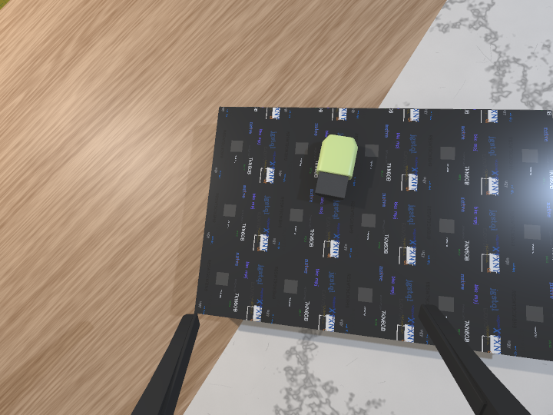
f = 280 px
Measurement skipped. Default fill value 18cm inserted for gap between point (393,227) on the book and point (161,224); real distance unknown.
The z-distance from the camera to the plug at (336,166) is 20cm.
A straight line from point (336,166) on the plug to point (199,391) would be 22cm long.
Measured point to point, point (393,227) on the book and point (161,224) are 20cm apart.
